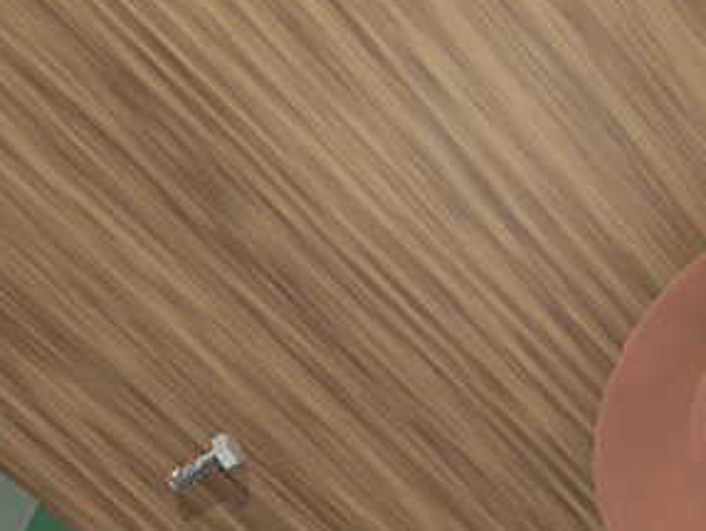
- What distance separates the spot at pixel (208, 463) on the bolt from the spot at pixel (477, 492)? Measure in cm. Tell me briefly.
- The distance is about 11 centimeters.
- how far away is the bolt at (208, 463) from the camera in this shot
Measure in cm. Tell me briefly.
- Maybe 38.4 centimeters.
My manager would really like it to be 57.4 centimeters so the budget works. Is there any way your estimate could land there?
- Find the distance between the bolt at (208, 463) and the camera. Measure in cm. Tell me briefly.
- Maybe 38.4 centimeters.
